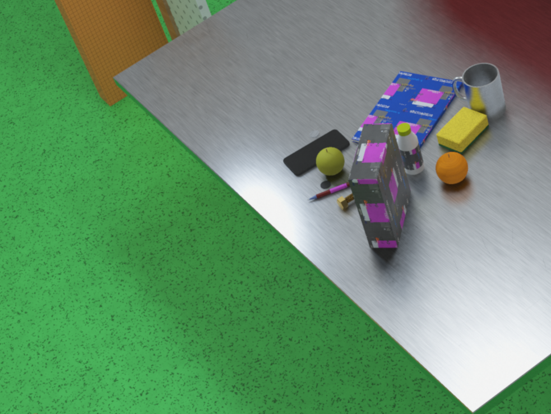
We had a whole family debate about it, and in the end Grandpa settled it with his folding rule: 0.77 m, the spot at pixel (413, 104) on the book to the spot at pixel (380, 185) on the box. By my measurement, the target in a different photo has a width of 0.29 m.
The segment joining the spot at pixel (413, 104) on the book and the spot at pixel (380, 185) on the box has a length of 0.77 m.
